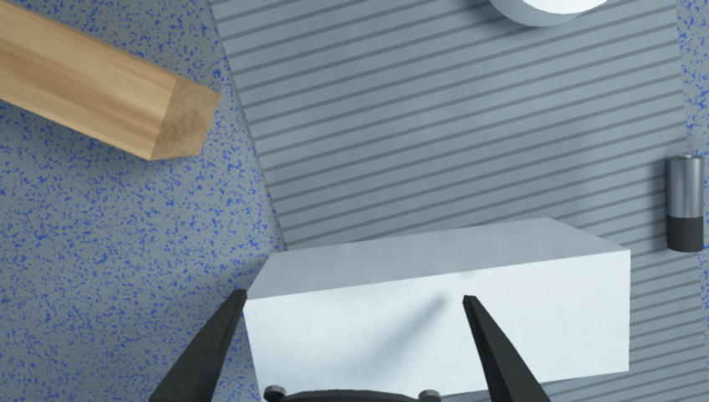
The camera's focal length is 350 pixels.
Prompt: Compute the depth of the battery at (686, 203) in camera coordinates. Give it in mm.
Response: 181 mm

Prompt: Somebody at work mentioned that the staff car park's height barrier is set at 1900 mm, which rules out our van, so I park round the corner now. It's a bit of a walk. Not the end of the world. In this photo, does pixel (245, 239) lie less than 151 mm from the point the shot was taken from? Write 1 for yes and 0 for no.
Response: 0

